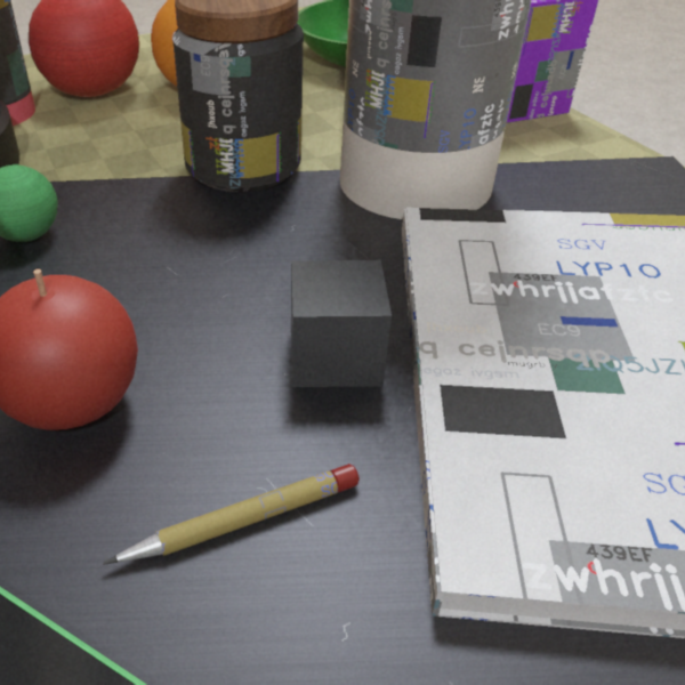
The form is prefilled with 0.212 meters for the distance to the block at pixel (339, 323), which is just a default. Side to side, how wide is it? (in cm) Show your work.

Distance ≈ 28.5 cm
Opposite edges: (291, 323), (389, 323)
Apparent span = 389 − 291 = 98 px
Focal length ≈ 740 px
Actual span = distance × apparent span ÷ focal length = 28.5 × 98 ÷ 740 = 3.8 cm
